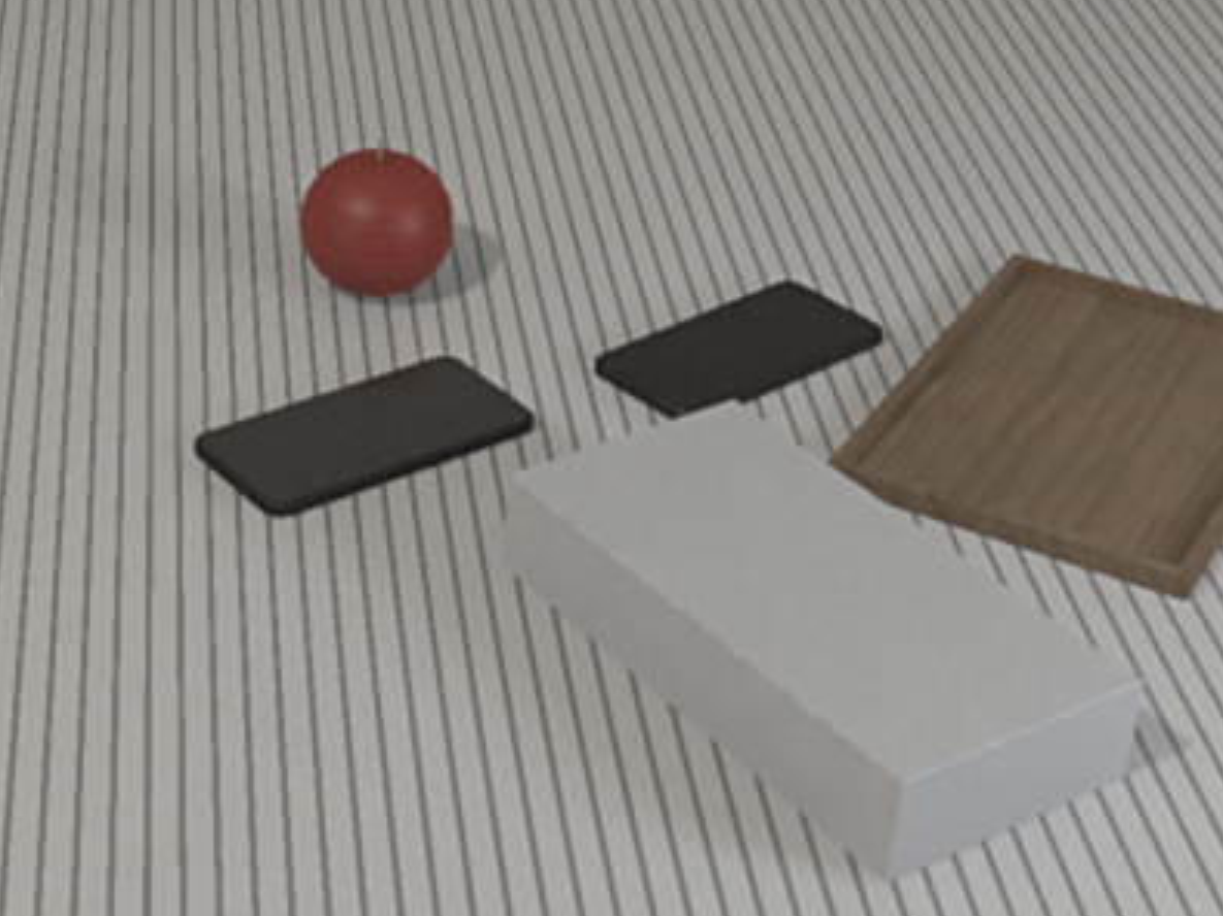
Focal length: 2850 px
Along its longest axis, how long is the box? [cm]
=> 25.1 cm.
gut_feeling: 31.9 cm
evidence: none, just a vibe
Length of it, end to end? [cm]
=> 25.1 cm.
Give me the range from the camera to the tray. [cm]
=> 133.1 cm.
